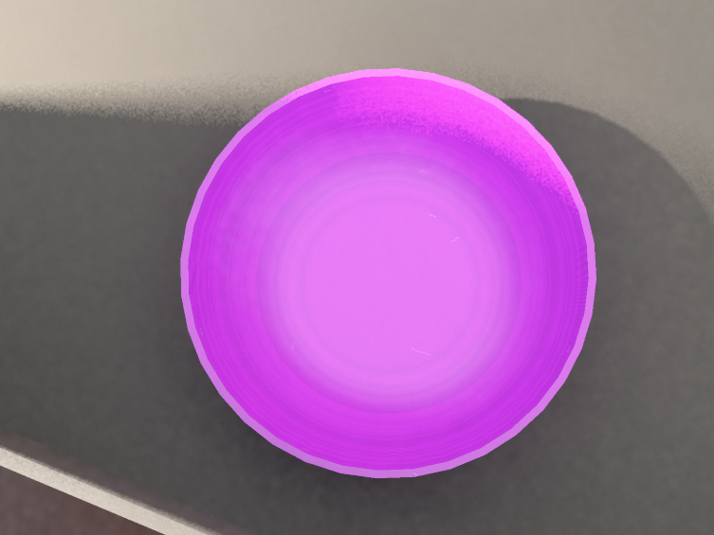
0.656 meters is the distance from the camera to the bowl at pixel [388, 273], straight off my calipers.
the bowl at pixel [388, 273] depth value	0.656 meters
